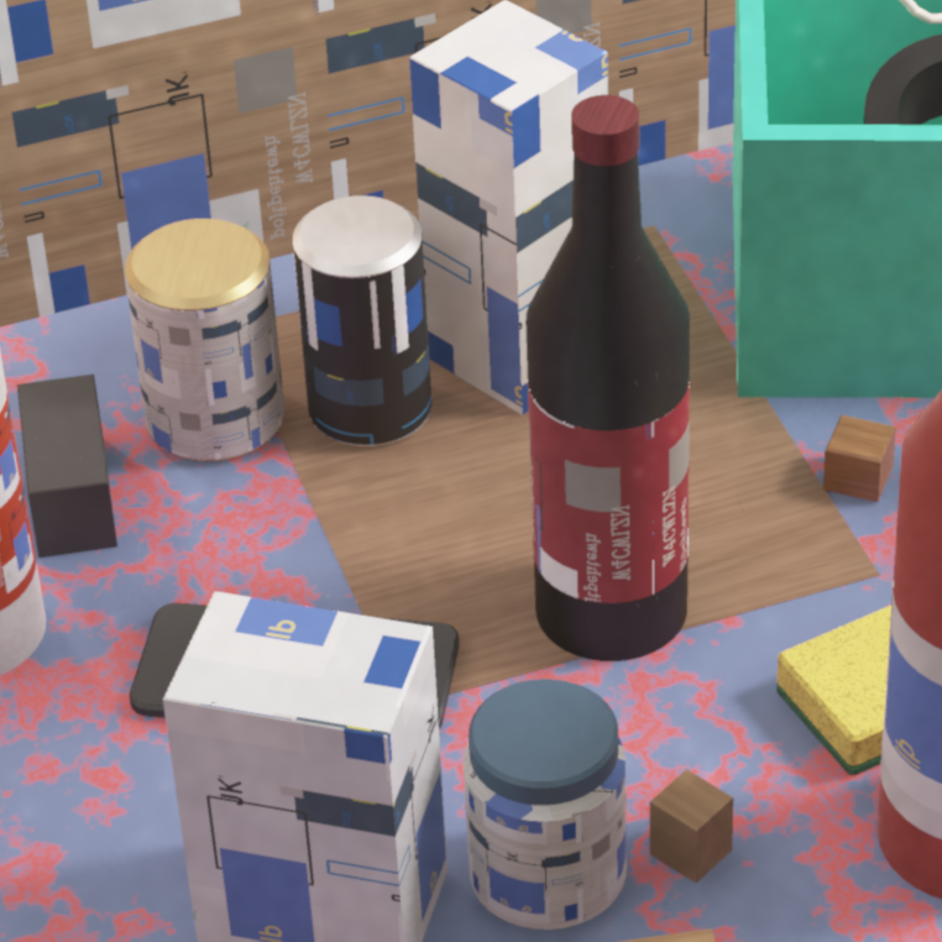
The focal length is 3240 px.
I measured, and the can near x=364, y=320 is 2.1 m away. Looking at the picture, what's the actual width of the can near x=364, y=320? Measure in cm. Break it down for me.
Distance from the camera = 210.0 cm (from the question)
Edge pixels: (300, 325), (426, 317)
Size in pixels = √((426 − 300)² + (325 − 317)²) = 126 px
True size = distance from the camera × size in pixels / focal length = 210.0 × 126 / 3240 = 8.2 cm
